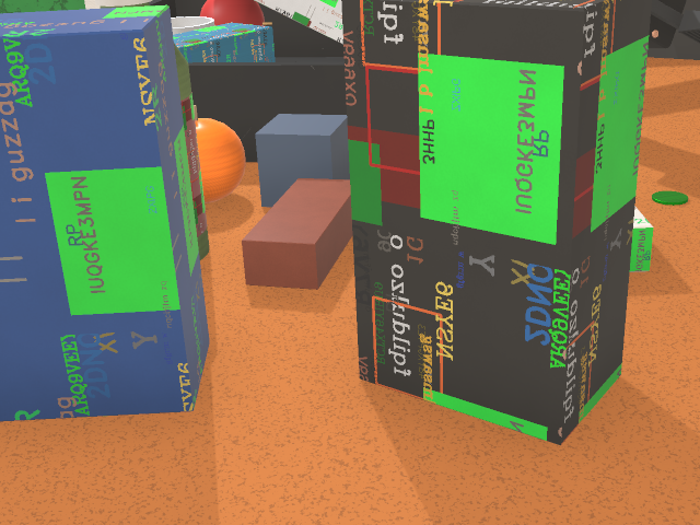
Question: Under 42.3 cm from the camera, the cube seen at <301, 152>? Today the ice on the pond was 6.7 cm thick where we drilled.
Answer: No.

